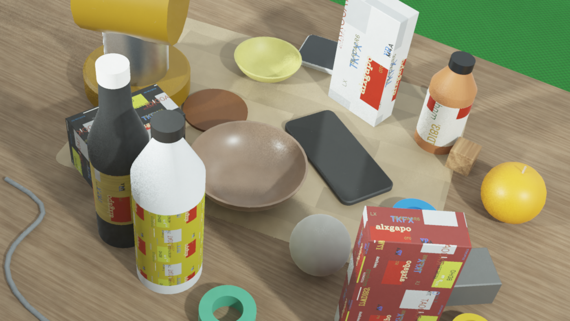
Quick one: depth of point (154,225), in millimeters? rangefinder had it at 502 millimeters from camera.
502 millimeters
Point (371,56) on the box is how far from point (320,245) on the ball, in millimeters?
Roughly 205 millimeters
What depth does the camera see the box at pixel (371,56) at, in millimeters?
Roughly 671 millimeters
